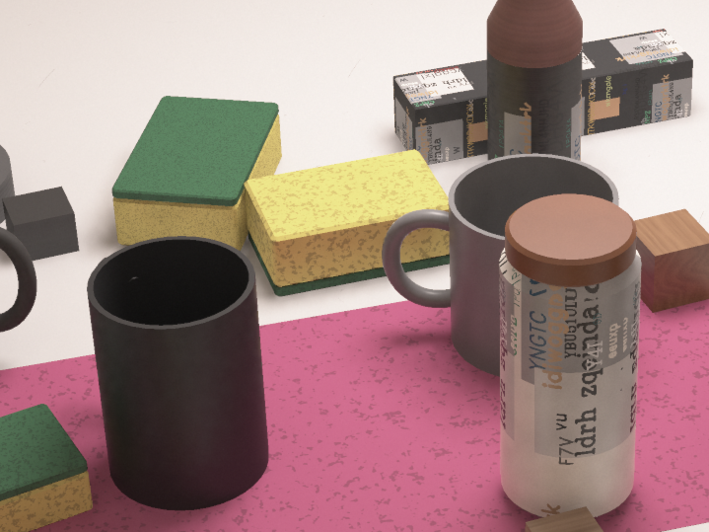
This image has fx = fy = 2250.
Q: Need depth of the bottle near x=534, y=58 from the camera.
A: 129.3 cm
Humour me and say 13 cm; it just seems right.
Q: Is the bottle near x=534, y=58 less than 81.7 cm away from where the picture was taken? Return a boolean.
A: false
